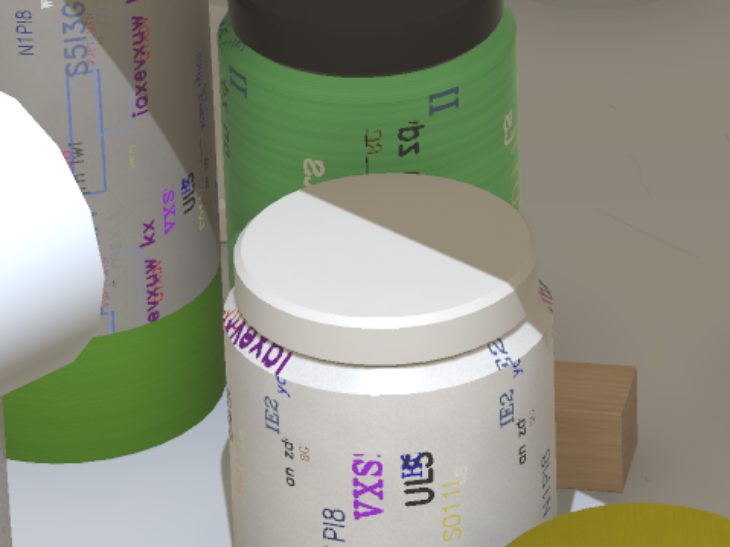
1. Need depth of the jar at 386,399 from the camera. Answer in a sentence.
Along the camera's viewing axis, the jar at 386,399 is 1.77 m out.
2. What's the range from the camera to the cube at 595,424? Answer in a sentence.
The cube at 595,424 sits 1.86 m from the camera.
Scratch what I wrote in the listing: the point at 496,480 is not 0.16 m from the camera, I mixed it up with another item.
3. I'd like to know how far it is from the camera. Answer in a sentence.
The camera is separated from the point at 496,480 by 1.8 m.
